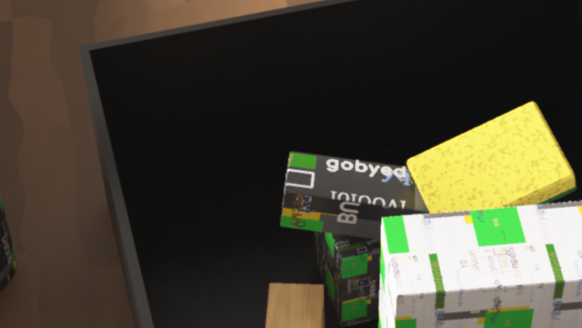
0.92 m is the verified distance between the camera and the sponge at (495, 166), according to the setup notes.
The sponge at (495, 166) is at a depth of 0.92 m.
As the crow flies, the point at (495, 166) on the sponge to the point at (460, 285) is 0.144 m.
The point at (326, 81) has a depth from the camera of 1.087 m.
